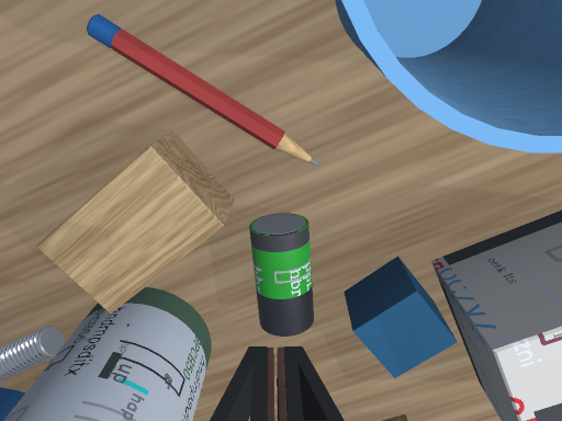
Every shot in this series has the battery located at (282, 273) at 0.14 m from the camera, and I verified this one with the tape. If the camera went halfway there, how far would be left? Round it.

0.07 m

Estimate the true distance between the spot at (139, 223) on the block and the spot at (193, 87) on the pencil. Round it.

0.05 m

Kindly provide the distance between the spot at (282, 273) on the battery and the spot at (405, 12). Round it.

0.09 m

